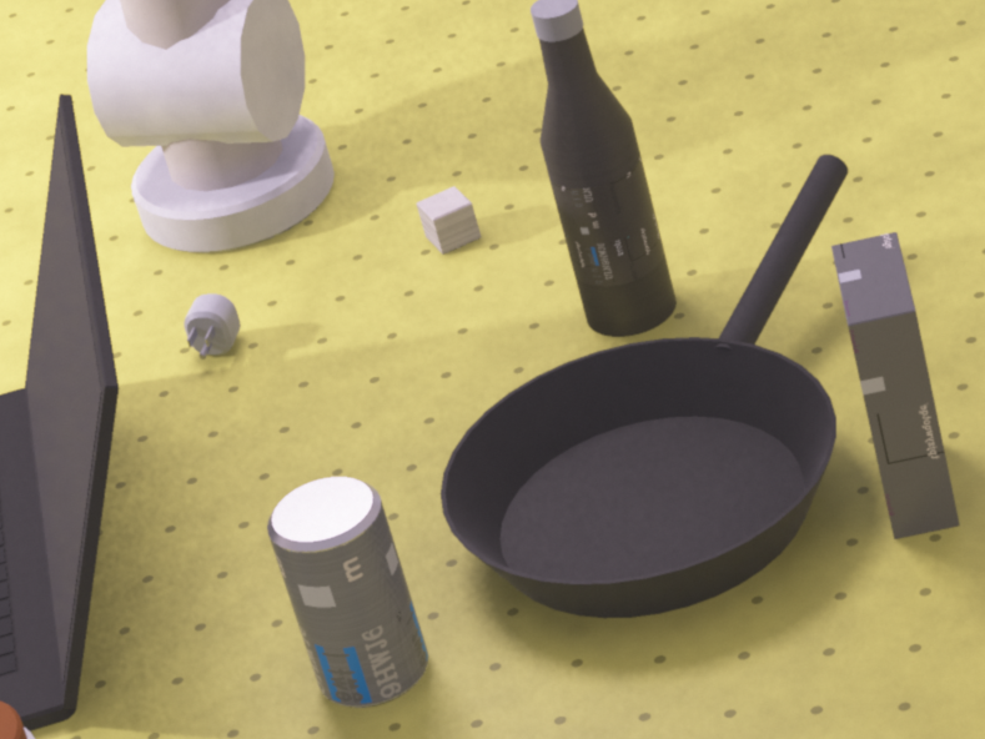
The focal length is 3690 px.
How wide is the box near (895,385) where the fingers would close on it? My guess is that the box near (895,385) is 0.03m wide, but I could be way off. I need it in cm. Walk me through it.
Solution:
Depth ≈ 208.3 cm
Opposite edges: (863, 392), (929, 378)
Span in pixels = sqrt((929 - 863)^2 + (392 - 378)^2) = 67 px
Physical span = depth * span in pixels / focal length = 208.3 * 67 / 3690 = 3.8 cm
